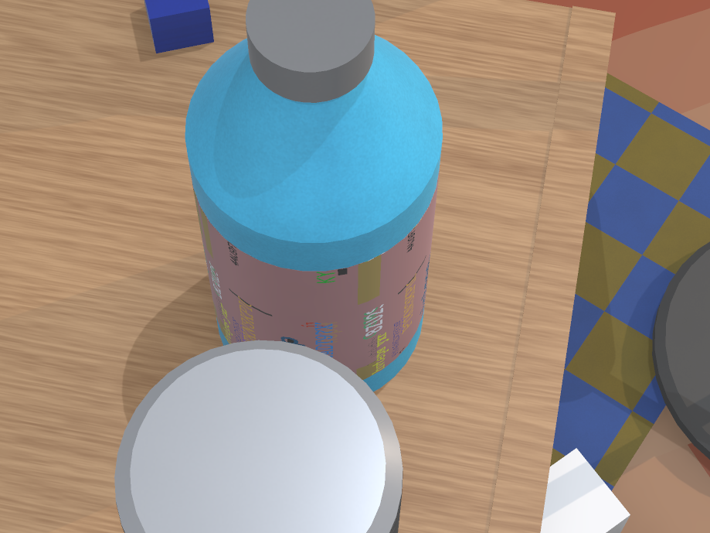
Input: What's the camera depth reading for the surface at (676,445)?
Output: That's 84.4 cm.
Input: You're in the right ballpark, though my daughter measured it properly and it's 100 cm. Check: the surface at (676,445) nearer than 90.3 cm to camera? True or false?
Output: false
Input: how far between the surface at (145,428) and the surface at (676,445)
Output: I get 63.2 cm.
